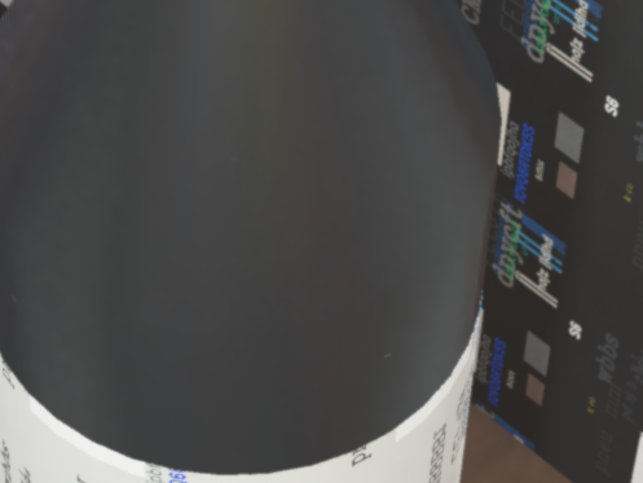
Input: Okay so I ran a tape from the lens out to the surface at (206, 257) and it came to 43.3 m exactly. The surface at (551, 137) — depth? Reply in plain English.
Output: Around 58.3 centimeters.
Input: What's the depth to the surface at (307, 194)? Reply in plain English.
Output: It's 43 centimeters away.
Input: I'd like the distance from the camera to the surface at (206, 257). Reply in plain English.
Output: Roughly 43.3 centimeters. The 43.3 m figure must have the wrong number or unit.
